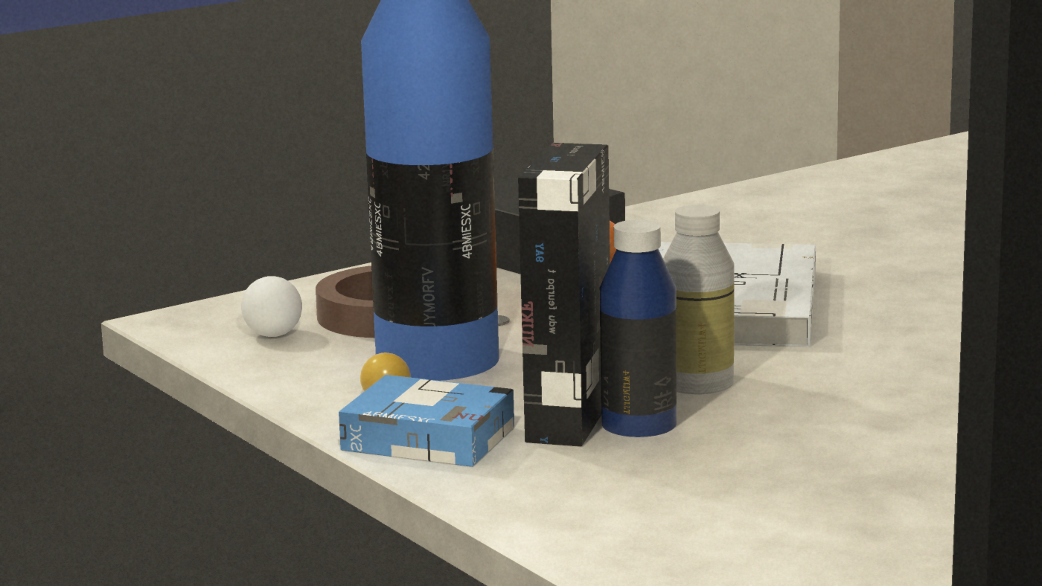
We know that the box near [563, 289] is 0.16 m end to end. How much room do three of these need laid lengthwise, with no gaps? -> 0.48 m.
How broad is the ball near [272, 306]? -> Approx. 0.04 m.
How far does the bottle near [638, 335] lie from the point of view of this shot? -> Approx. 1.19 m.
